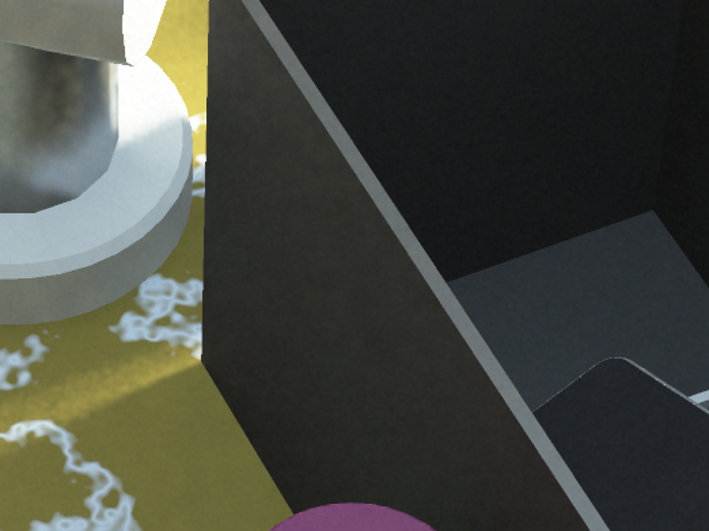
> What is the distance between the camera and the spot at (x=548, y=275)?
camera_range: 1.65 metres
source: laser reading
1.65 metres
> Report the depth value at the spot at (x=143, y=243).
1.62 metres
